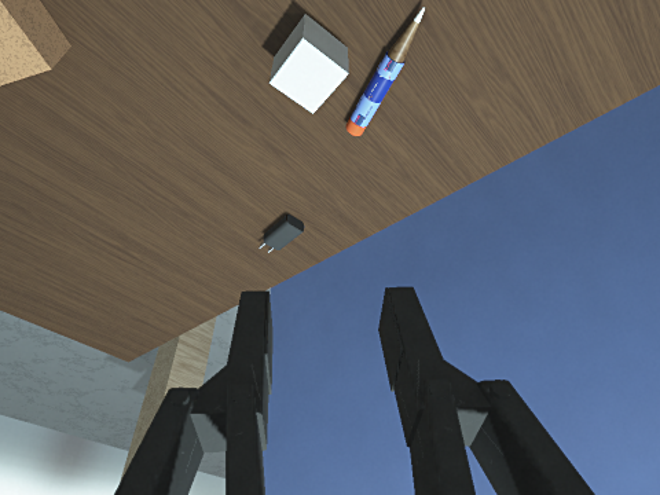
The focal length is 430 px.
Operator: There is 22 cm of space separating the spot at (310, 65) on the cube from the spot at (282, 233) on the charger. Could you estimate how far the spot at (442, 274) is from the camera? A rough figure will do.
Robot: 89 cm
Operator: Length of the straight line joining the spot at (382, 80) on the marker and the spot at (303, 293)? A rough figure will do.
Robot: 85 cm
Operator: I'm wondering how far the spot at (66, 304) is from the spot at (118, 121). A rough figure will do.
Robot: 40 cm
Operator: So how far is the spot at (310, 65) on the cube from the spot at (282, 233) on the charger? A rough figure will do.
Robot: 22 cm
